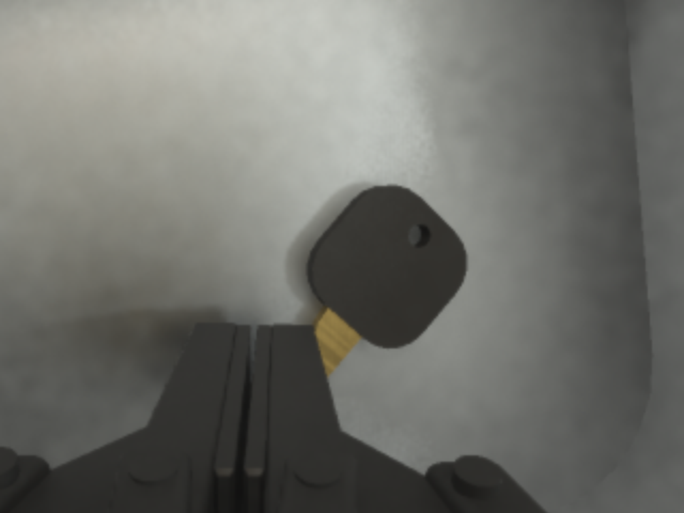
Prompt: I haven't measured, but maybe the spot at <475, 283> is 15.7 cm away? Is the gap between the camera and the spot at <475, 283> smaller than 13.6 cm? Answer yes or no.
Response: Yes

